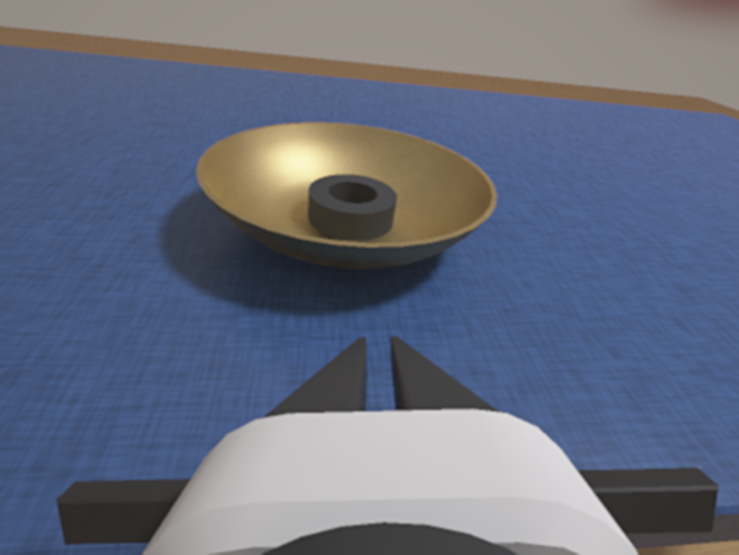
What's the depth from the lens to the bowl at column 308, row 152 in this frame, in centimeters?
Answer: Looks like 31.5 cm.
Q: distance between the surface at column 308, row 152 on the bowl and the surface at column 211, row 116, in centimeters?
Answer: Straight line: 17.9 cm.
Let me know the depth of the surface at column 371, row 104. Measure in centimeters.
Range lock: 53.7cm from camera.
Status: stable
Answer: 53.7 cm from the camera.
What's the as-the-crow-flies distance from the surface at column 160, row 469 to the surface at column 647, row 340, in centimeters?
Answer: It comes to 23.2 cm.
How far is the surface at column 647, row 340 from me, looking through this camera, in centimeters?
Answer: 22 cm from the camera.
